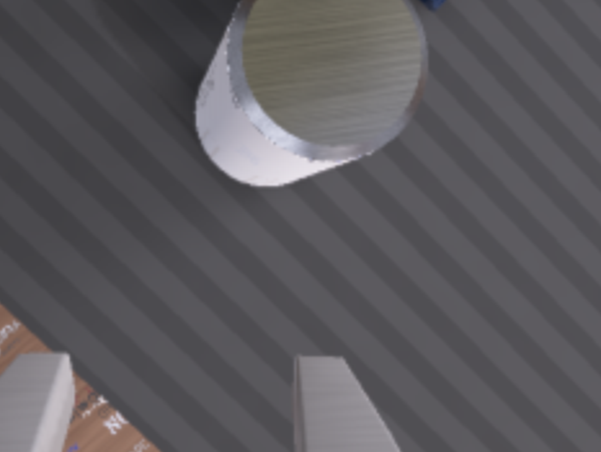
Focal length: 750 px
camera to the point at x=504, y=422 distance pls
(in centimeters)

37.9

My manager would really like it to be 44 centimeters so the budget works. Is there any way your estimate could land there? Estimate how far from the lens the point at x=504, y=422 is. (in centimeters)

37.9

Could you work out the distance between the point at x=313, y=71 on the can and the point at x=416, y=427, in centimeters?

20.6

